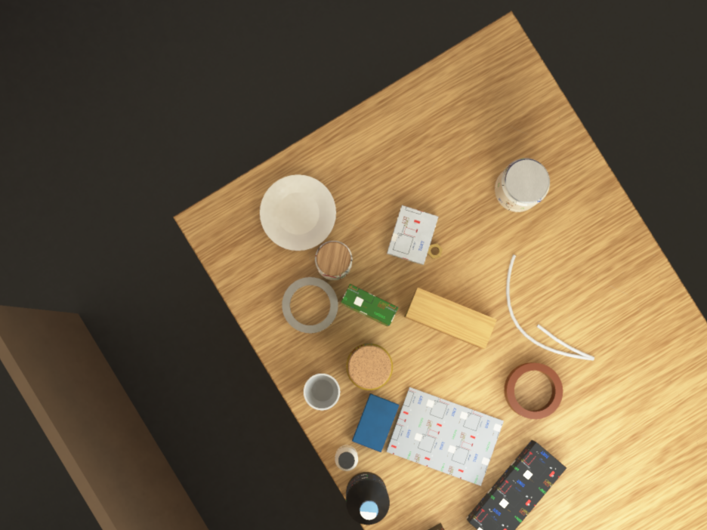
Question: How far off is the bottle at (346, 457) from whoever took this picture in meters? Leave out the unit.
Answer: 2.66

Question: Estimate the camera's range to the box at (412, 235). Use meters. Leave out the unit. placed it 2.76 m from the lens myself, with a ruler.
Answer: 2.76

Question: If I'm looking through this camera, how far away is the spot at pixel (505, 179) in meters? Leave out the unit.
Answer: 2.64

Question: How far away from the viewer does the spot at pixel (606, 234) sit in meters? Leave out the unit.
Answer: 2.79

